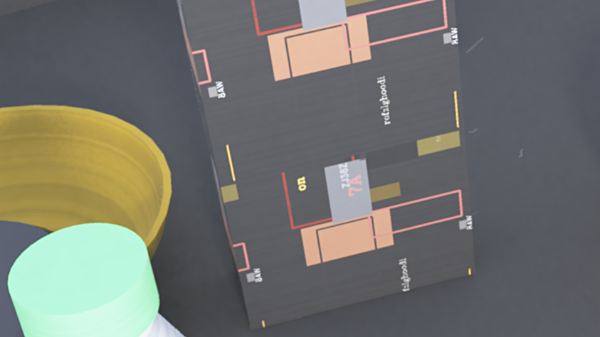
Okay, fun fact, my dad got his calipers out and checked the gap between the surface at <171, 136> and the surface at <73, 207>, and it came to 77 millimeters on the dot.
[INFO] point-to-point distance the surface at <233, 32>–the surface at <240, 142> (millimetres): 45
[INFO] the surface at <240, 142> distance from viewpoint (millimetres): 480
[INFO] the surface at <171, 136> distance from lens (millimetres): 650
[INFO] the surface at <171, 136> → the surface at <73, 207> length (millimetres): 77
